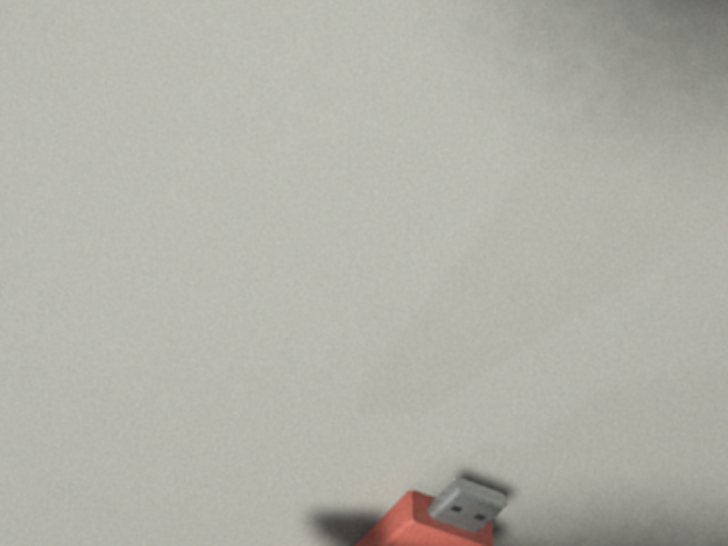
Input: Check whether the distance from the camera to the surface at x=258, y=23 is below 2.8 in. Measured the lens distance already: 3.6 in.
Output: No.
